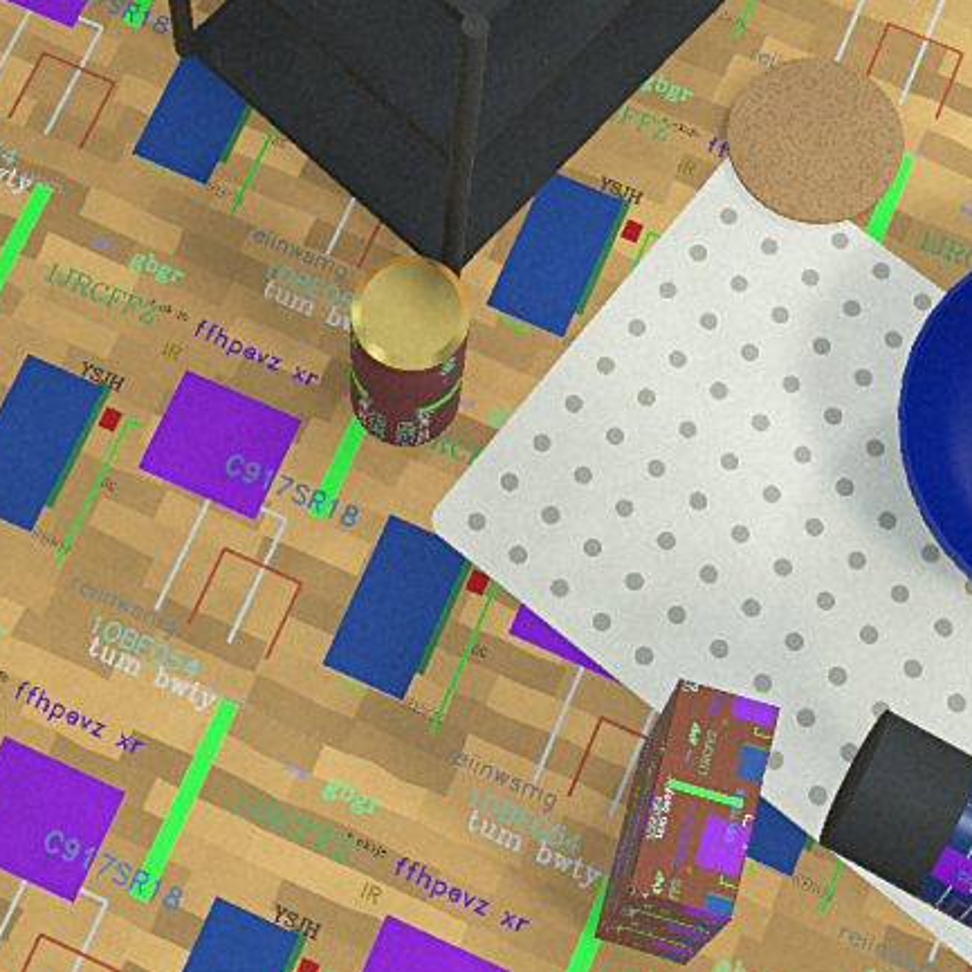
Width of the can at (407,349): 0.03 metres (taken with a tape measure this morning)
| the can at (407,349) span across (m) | 0.03 |
